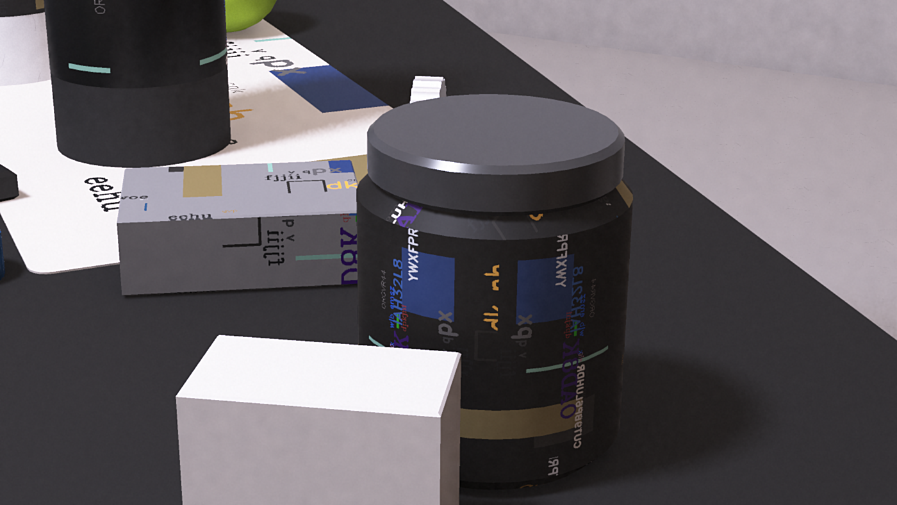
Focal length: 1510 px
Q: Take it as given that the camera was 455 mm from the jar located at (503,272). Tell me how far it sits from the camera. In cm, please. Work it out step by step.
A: Depth ~ 45.5 cm (as stated)
There's nothing to calculate: the depth is 45.5 cm.
